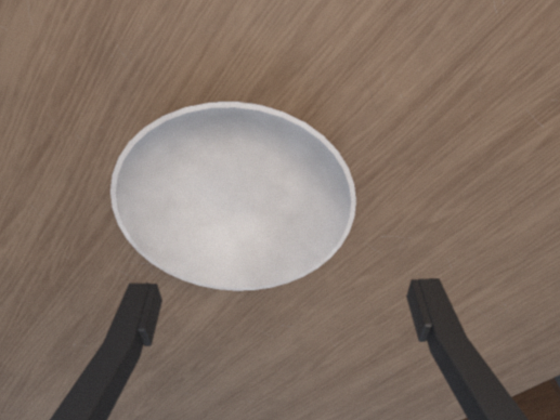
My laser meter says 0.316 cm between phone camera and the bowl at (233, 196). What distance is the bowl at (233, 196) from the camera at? 0.316 cm can't be right. It looks like about 0.316m.
